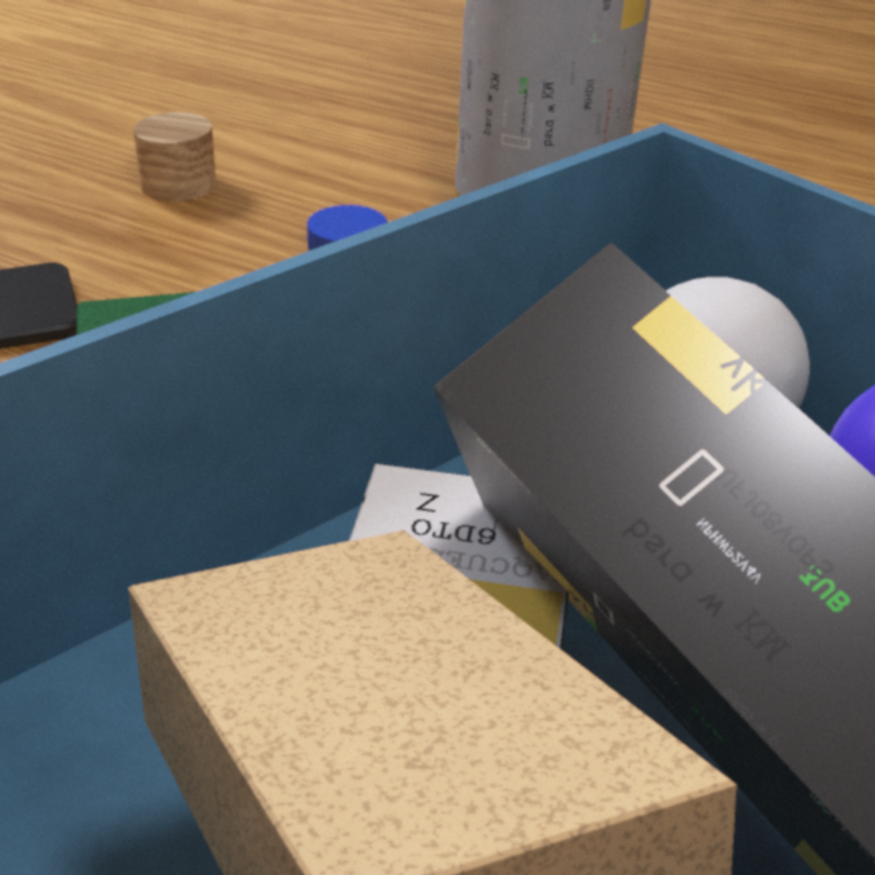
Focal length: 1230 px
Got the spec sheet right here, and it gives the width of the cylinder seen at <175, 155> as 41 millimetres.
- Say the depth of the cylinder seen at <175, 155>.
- about 655 millimetres
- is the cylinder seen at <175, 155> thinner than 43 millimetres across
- yes
